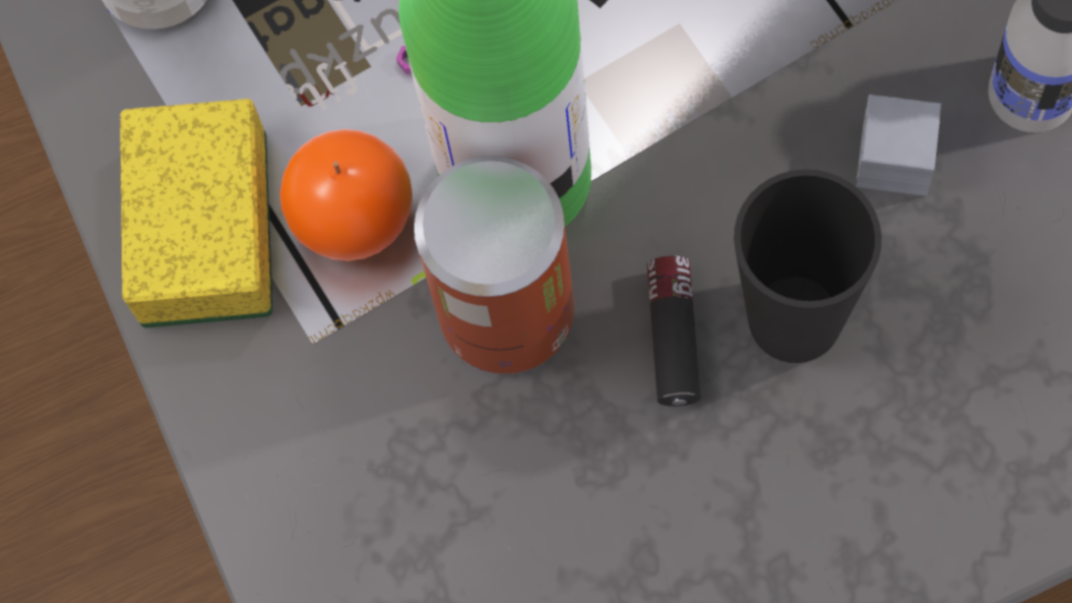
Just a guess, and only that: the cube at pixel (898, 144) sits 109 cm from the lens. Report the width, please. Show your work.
Distance: about 111.3 cm
Endpoints: (862, 140), (936, 150)
Span in the image = sqrt((936 - 862)^2 + (150 - 140)^2) = 75 px
Focal length: about 2300 px
Actual span = distance * span in the image / focal length = 111.3 * 75 / 2300 = 3.6 cm
